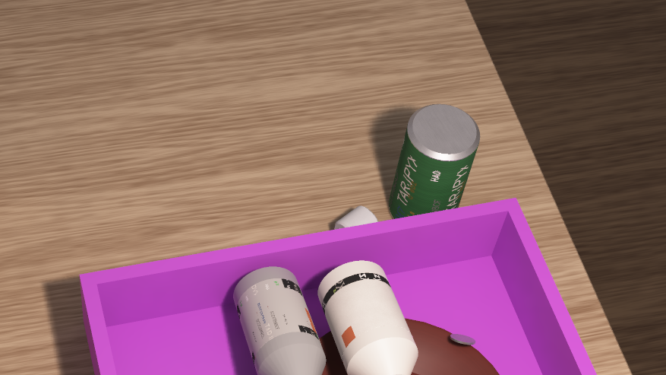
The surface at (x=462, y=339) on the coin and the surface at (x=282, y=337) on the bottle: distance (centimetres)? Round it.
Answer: 17 cm
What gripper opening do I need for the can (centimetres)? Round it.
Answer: 6 cm
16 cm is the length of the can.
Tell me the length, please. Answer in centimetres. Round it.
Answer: 16 cm
